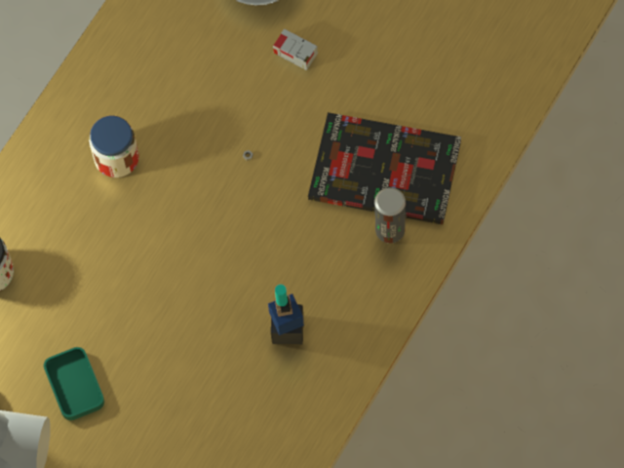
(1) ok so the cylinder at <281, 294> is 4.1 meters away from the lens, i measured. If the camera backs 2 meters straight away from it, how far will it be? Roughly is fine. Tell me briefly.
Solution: That comes to 6.1 meters.
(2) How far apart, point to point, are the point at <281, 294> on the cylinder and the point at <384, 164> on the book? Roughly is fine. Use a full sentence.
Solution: The segment joining the point at <281, 294> on the cylinder and the point at <384, 164> on the book has a length of 0.4 meters.
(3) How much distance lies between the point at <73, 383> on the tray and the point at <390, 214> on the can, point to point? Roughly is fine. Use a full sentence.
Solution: A straight line from the point at <73, 383> on the tray to the point at <390, 214> on the can would be 0.6 meters long.
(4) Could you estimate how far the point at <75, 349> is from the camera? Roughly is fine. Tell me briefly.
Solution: The depth of the point at <75, 349> is 4.3 meters.
